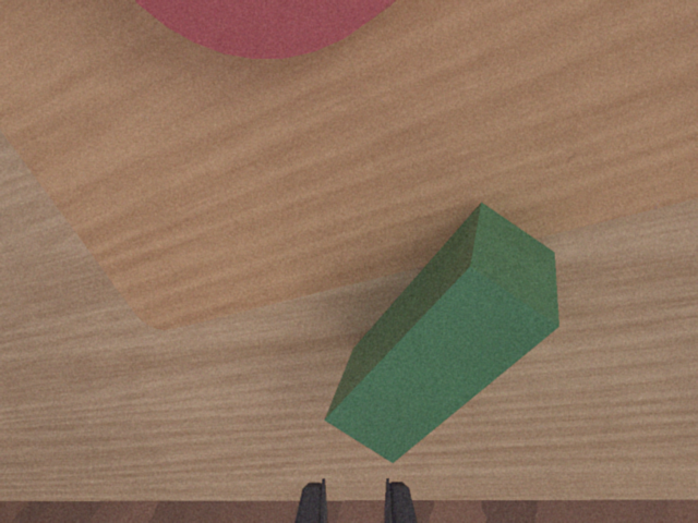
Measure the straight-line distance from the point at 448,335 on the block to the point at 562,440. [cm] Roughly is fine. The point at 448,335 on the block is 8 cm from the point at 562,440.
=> 8
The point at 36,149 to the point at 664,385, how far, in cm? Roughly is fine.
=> 20
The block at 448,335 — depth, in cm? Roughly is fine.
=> 13
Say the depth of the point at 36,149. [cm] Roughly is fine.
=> 17
